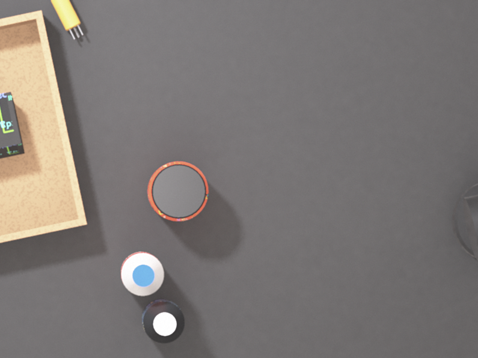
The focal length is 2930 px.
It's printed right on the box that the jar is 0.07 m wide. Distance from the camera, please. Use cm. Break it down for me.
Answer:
Physical span ≈ 7.0 cm, as given
Edge pixels: (147, 191), (207, 191)
Apparent span = 207 - 147 = 60 px
Depth = focal length × physical span / apparent span = 2930 × 7.0 / 60 = 341.8 cm
